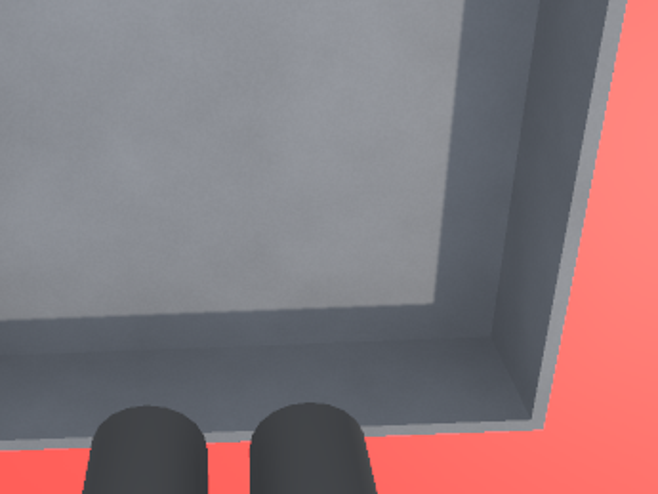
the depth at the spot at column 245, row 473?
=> 10.6 in
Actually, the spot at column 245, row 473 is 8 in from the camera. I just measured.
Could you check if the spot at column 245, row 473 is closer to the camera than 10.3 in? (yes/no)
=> yes
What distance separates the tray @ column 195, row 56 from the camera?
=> 5.6 in
